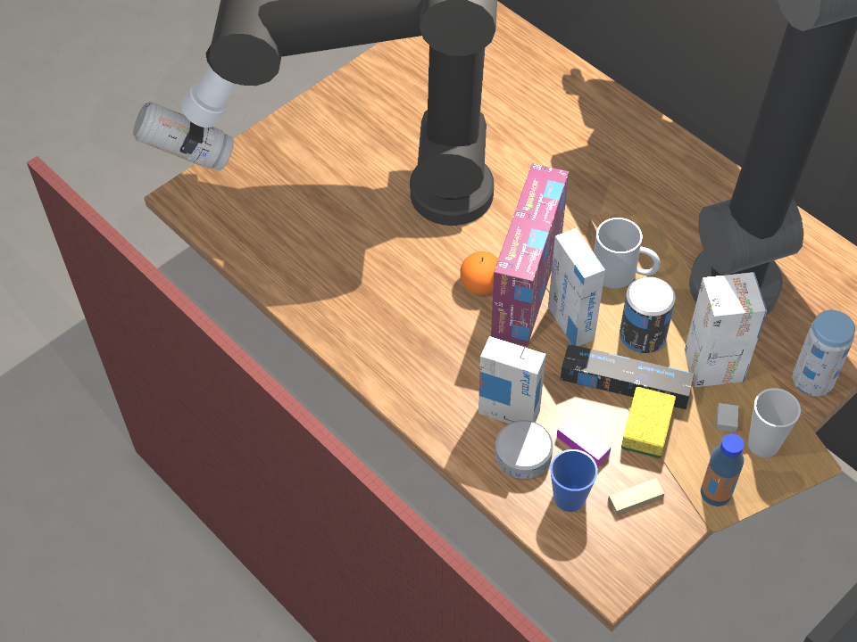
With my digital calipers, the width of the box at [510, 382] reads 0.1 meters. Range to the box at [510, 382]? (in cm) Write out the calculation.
Actual size: about 10.0 cm (given)
Opposite edges: (480, 377), (542, 384)
Size in pixels = sqrt((542 - 480)^2 + (384 - 377)^2) = 62 px
Focal length: about 1360 px
Distance from the camera = focal length * actual size / size in pixels = 1360 * 10.0 / 62 = 219.4 cm
